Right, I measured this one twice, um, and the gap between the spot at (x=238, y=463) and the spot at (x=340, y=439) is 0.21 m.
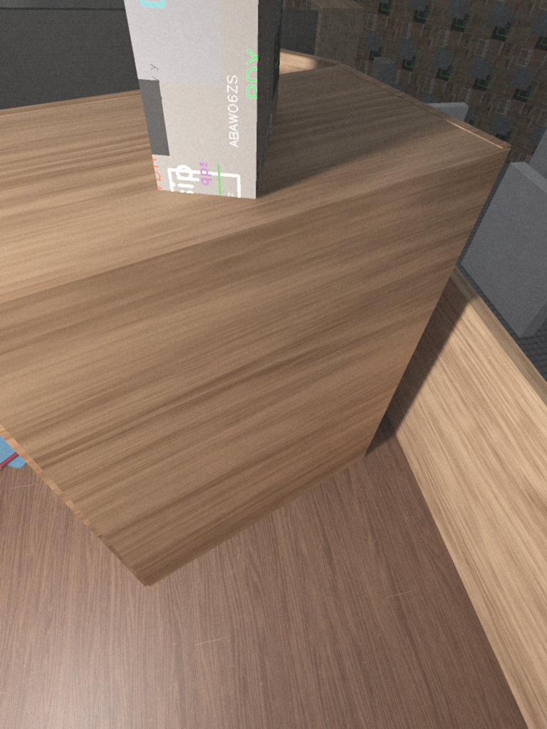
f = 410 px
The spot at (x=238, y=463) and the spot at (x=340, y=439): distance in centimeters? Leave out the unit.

21

